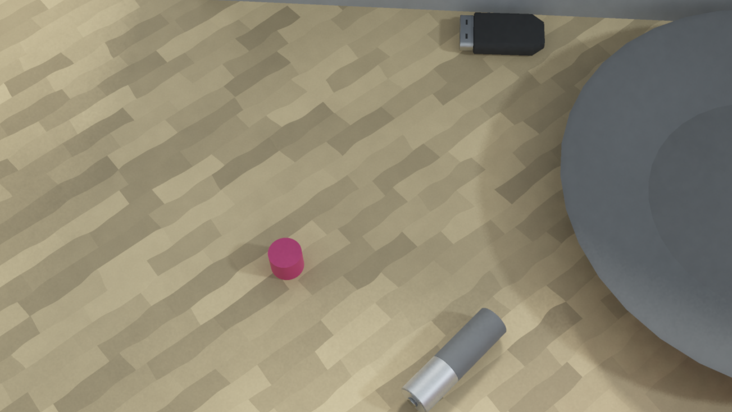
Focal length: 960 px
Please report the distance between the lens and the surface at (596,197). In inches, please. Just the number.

16.8

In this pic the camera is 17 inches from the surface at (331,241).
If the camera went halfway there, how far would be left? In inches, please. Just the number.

8.5

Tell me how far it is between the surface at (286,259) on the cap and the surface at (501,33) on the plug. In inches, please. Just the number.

6.4

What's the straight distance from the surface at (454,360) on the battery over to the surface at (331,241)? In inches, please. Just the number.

3.3

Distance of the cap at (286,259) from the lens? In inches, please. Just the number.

16.3

